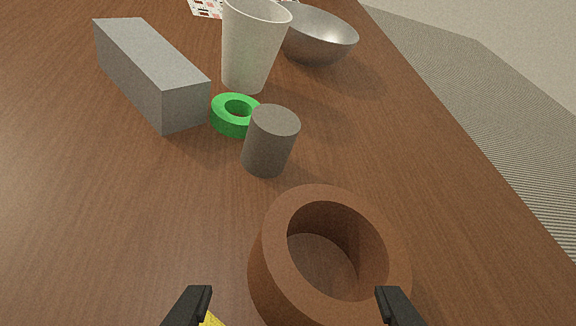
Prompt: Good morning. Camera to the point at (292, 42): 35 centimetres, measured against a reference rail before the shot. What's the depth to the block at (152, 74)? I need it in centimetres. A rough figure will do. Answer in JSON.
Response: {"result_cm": 21}

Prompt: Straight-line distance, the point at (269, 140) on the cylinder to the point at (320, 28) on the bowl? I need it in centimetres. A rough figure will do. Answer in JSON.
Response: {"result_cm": 30}

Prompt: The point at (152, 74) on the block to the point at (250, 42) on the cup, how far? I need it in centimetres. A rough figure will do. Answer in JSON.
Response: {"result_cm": 9}

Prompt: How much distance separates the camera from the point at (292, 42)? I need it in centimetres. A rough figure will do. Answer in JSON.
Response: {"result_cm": 35}

